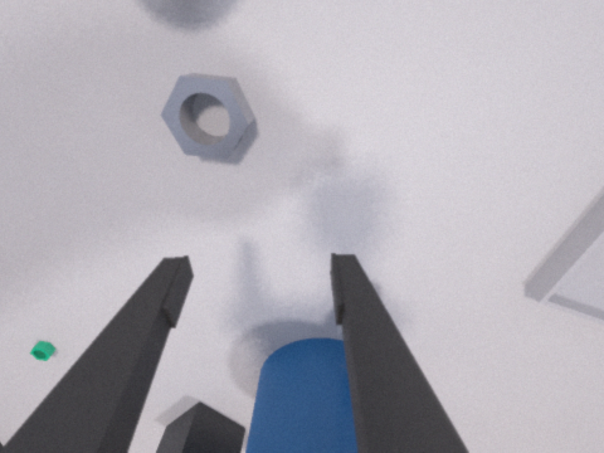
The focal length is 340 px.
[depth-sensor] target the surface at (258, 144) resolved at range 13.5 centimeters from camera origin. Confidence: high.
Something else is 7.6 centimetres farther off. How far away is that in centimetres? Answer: 21.1 centimetres
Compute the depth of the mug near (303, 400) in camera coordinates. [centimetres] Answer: 15.1 centimetres
